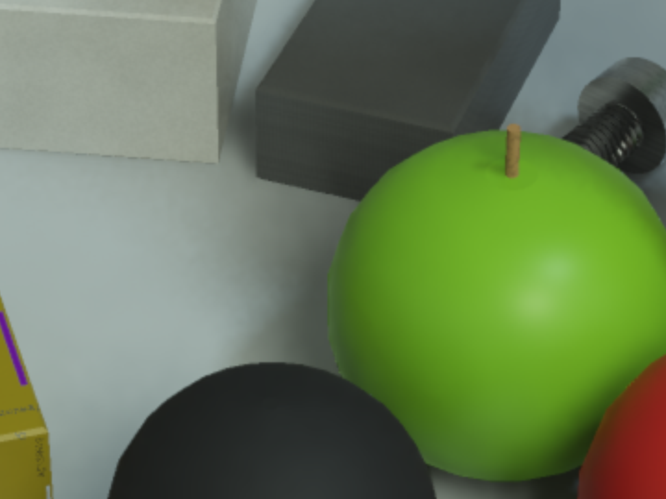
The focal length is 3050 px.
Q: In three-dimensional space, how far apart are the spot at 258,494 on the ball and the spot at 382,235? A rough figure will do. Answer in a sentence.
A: My estimate is 0.07 m.
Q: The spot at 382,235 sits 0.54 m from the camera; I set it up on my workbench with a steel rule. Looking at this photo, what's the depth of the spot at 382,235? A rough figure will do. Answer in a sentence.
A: The camera is 0.54 m from the spot at 382,235.
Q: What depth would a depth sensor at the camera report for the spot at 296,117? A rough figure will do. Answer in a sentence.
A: That's 0.62 m.
